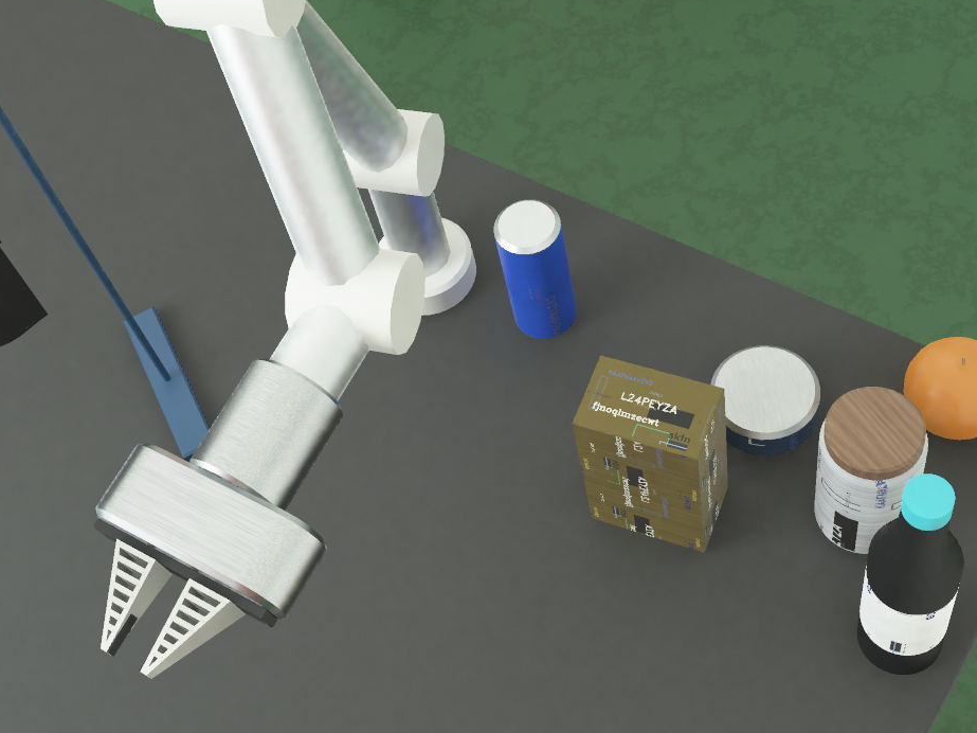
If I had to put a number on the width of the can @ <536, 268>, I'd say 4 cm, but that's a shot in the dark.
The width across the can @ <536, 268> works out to 5 cm.
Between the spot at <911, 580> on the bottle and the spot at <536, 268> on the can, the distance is 38 cm.
